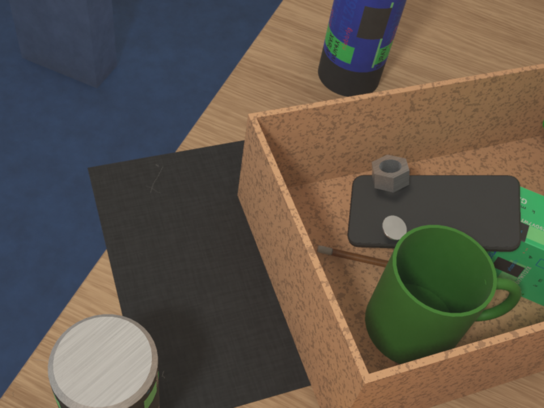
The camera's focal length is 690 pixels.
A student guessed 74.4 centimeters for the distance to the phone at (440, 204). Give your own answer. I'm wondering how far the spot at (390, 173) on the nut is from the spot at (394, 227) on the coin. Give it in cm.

5 centimeters

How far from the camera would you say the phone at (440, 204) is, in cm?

63.2 centimeters

